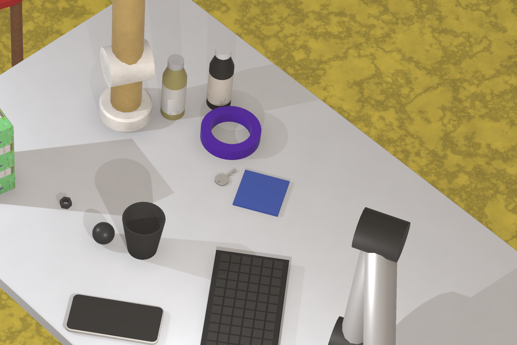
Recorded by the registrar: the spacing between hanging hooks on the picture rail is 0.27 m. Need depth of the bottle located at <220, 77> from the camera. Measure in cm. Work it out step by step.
True span ≈ 4.6 cm
Endpoints: (208, 75), (233, 77)
Span in pixels = sqrt((233 - 208)^2 + (77 - 75)^2) = 25 px
Focal length ≈ 1900 px
Depth = focal length * true span / span in pixels = 1900 * 4.6 / 25 = 349.6 cm
